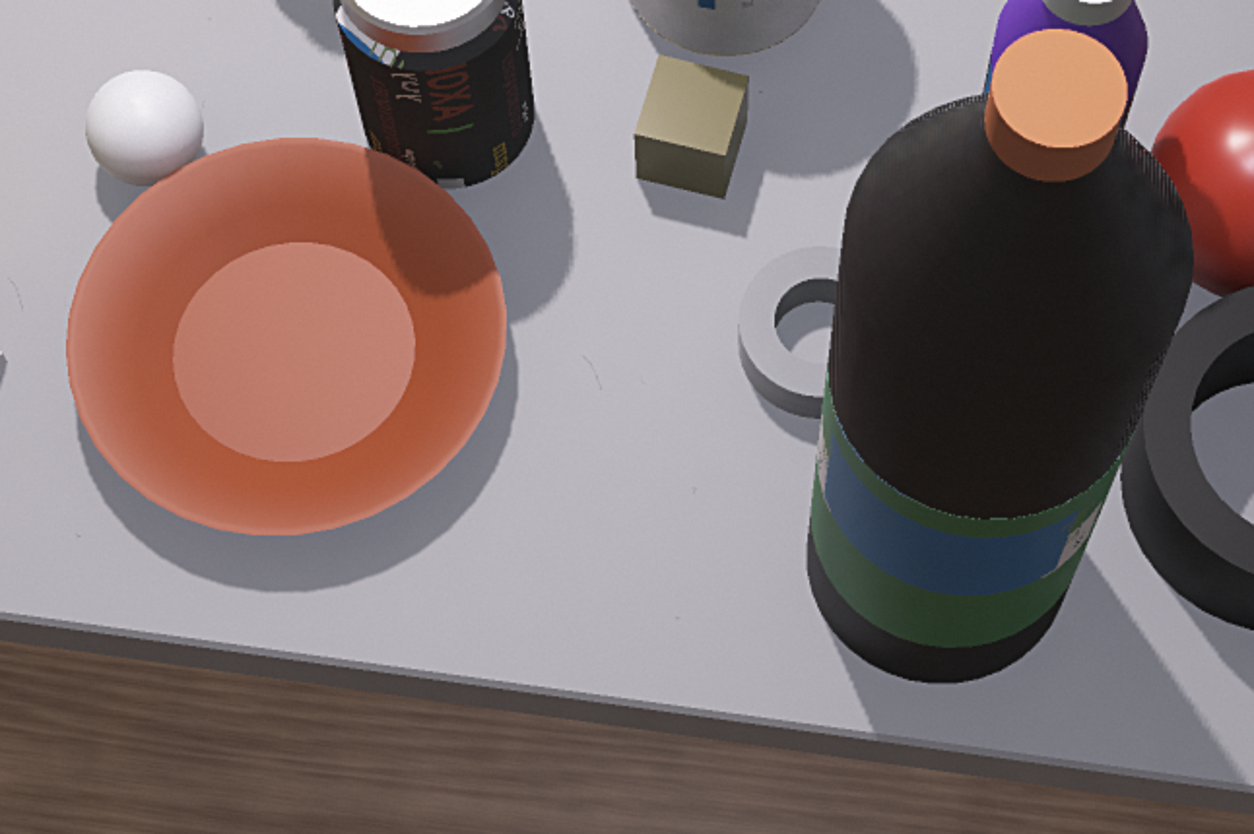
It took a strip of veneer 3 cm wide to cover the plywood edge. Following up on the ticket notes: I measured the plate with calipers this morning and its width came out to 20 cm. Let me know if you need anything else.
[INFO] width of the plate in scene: 20 cm
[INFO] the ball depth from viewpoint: 118 cm
